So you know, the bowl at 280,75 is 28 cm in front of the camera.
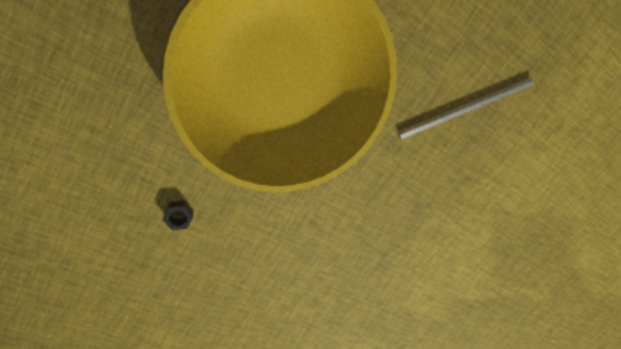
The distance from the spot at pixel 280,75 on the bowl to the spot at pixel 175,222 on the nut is 12.3 cm.
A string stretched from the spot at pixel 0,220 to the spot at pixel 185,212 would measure 11.6 cm.
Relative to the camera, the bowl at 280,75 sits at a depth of 28 cm.
